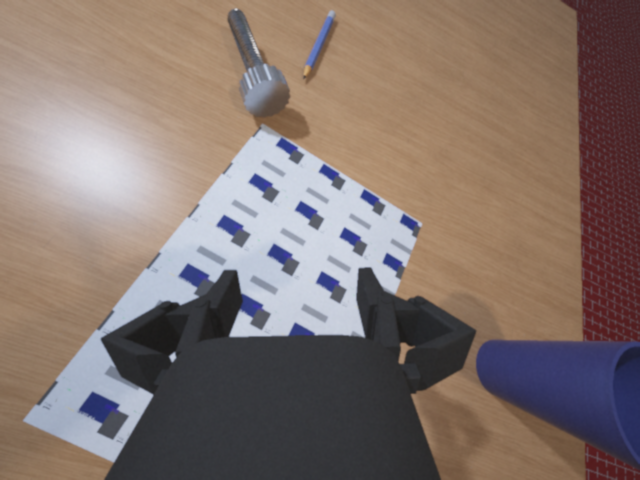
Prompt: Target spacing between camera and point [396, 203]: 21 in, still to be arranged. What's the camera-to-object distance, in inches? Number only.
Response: 11

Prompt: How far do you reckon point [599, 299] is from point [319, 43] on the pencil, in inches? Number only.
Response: 68.4

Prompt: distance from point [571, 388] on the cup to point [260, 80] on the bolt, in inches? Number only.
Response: 13.5

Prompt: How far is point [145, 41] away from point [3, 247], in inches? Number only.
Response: 9

